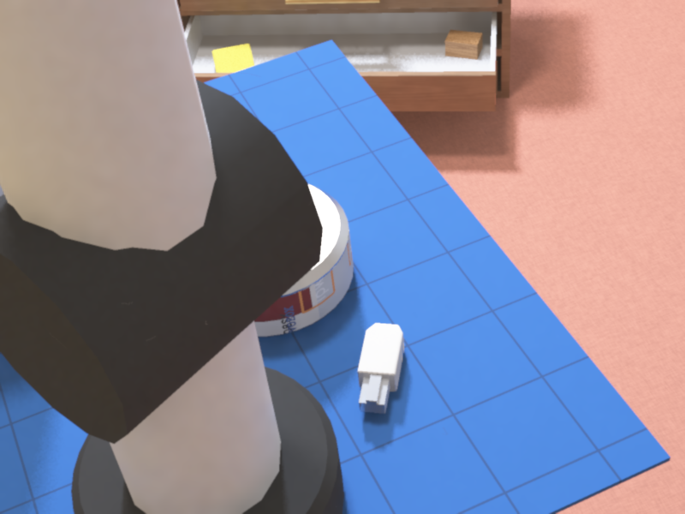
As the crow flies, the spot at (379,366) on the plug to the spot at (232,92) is 24.8 cm.
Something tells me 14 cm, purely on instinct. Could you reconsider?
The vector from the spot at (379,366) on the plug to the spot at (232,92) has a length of 24.8 cm.
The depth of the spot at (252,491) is 43.4 cm.
